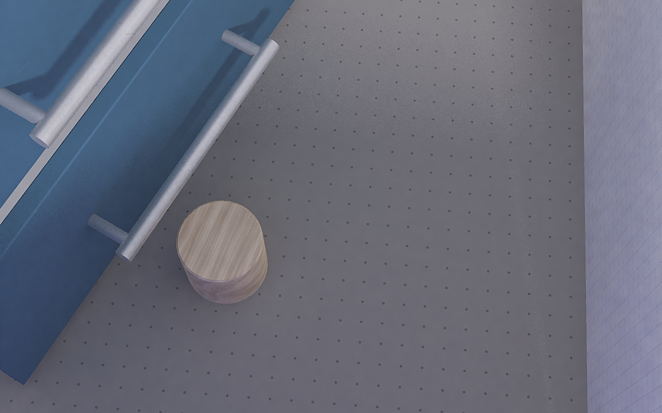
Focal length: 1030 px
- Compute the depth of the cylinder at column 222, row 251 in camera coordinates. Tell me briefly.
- 648 mm from the camera.
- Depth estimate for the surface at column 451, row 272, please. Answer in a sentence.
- The surface at column 451, row 272 sits about 697 mm away.
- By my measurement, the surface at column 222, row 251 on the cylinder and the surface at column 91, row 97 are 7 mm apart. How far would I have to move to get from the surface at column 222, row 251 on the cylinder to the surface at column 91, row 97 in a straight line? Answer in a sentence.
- About 169 mm, going by the photo. Is 7 mm a typo?
